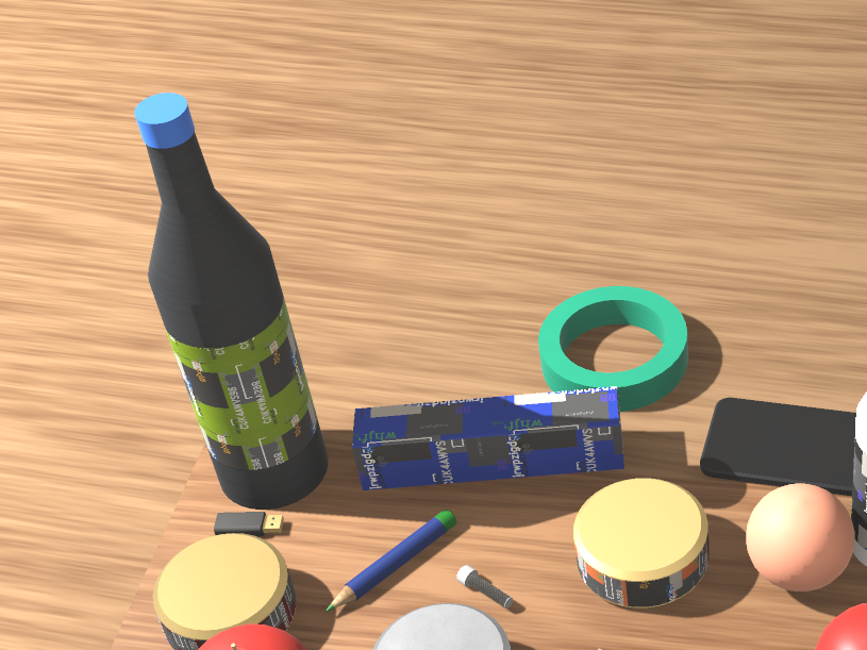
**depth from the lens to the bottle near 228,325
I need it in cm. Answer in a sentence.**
The bottle near 228,325 has a depth from the camera of 102.3 cm.

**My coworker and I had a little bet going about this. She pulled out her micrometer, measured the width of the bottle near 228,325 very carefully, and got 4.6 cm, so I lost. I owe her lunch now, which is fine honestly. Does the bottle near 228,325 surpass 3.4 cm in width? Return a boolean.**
true

